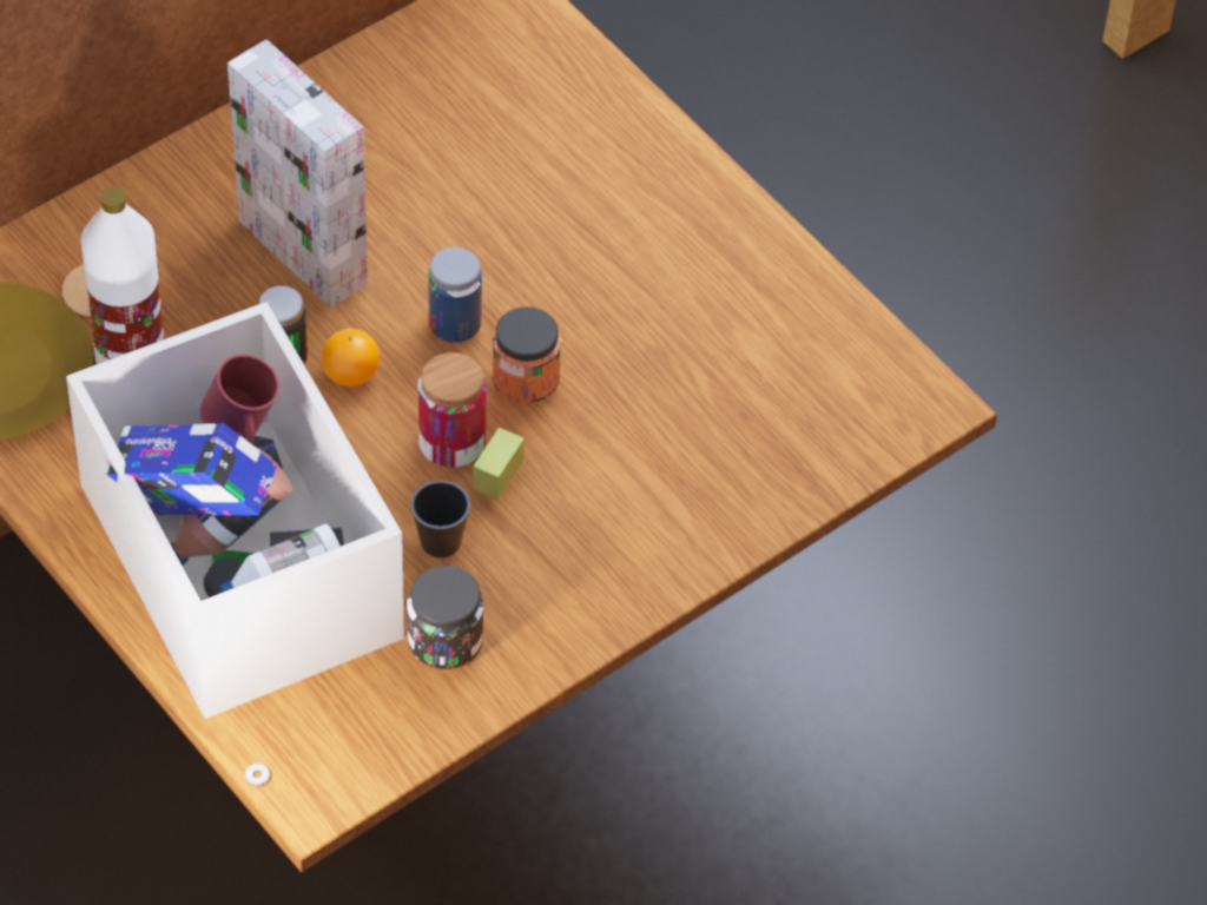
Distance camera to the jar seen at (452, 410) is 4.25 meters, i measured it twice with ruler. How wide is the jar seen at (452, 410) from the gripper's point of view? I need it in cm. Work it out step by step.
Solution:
Depth = 425.0 cm (from the question)
Edges: (419, 410), (485, 410)
Span in pixels = 485 - 419 = 66 px
Focal length ≈ 3940 px
True span = depth · span in pixels / focal length = 425.0 · 66 / 3940 = 7.1 cm
